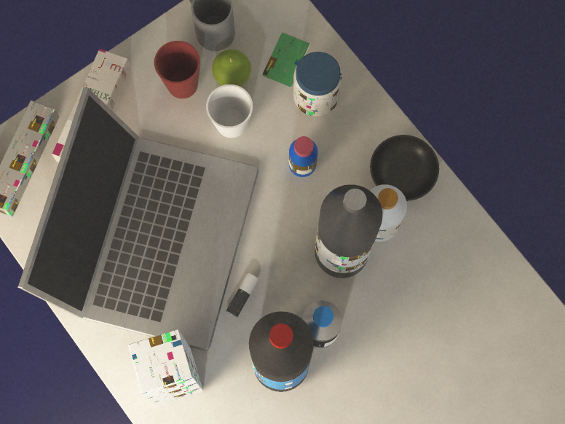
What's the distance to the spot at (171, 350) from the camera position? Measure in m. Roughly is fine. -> 1.4m.
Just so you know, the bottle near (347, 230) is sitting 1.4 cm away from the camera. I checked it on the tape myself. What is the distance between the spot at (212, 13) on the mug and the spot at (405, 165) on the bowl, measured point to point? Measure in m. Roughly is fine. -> 0.4m.
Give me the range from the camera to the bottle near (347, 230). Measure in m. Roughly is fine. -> That 1.4 cm doesn't fit this picture. I'd estimate 1.4m.
